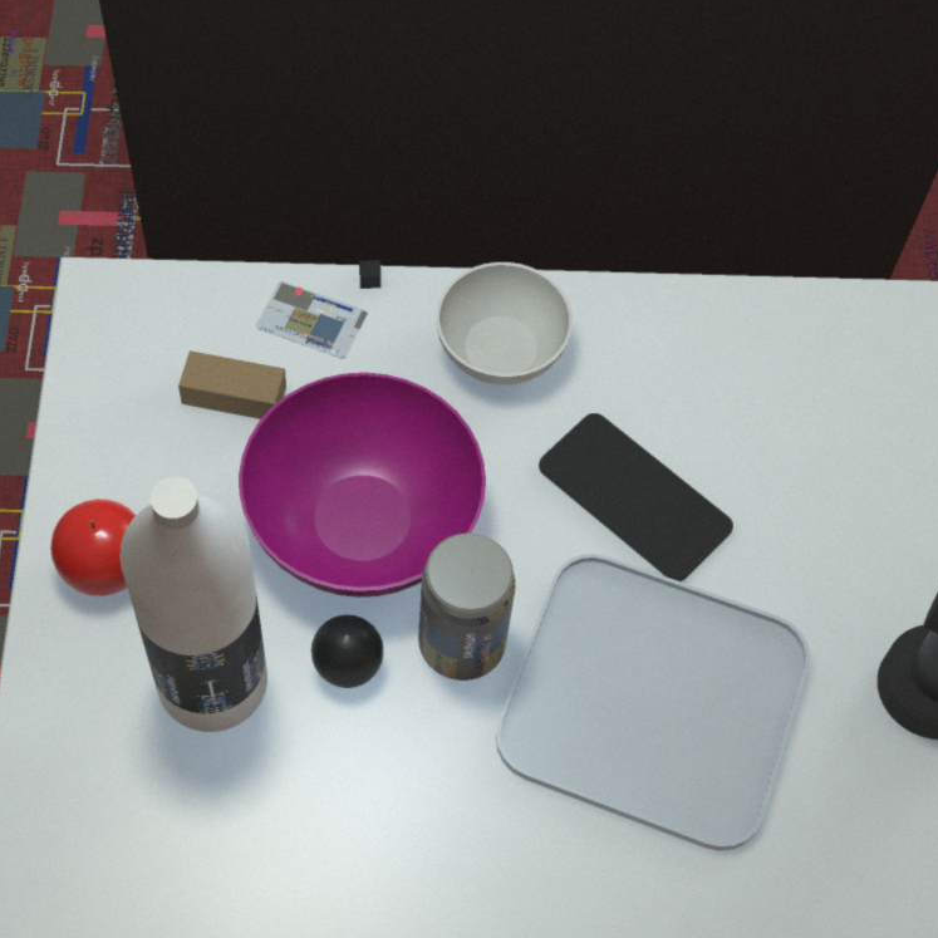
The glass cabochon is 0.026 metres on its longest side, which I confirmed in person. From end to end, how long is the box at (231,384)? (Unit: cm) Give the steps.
Distance from the camera ≈ 150.7 cm
Edges: (183, 376), (282, 395)
Size in the image = √((282 − 183)² + (395 − 376)²) = 101 px
Focal length ≈ 1790 px
Physical size = distance from the camera × size in the image ÷ focal length = 150.7 × 101 ÷ 1790 = 8.5 cm
